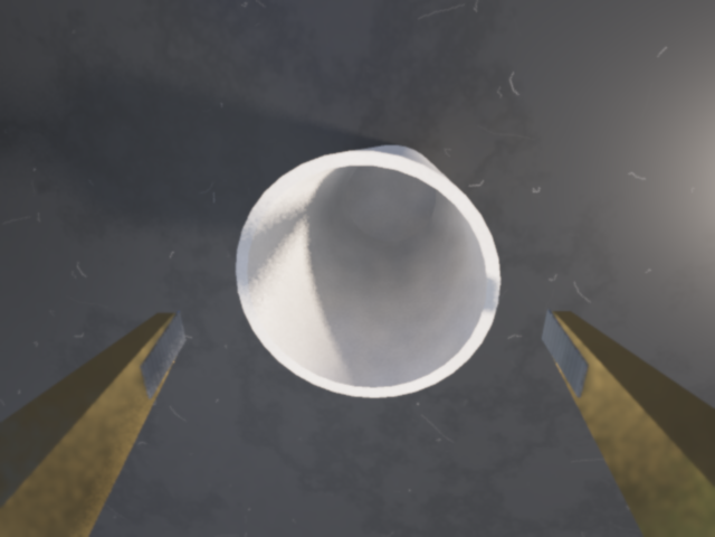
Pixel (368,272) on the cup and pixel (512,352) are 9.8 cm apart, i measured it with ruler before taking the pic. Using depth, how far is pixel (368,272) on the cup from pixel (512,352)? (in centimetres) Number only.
9.8
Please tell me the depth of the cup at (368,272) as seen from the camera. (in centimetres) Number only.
18.9
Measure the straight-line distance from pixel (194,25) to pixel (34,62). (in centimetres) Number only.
8.3
